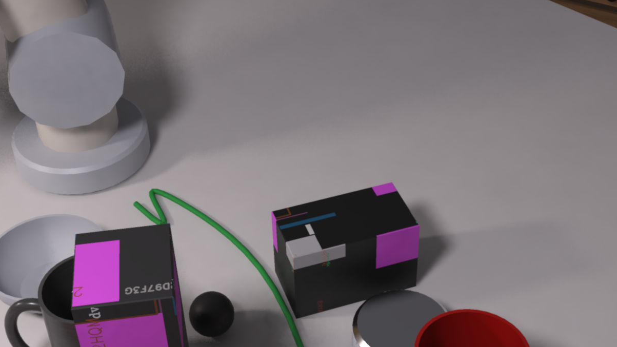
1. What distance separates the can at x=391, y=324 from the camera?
Approximately 834mm.
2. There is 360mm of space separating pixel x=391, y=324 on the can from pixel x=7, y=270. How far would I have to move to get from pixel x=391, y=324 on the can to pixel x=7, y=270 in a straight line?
It's 360mm, as stated.
